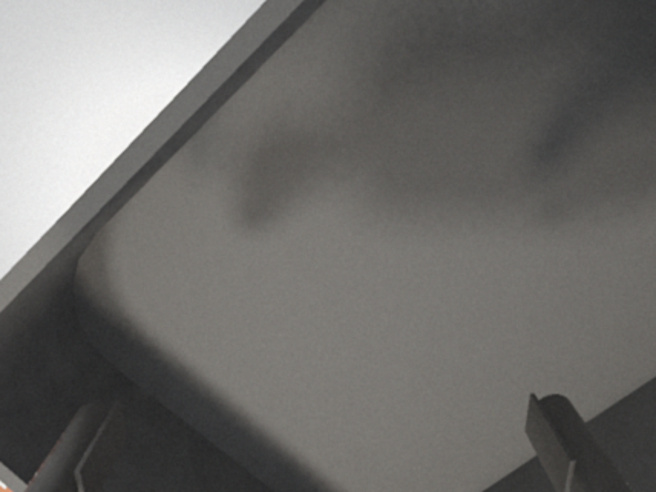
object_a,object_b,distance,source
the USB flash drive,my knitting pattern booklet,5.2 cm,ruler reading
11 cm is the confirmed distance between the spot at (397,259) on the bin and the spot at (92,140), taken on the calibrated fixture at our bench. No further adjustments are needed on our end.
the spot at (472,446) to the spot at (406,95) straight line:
14 cm
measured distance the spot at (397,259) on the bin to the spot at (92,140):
11 cm
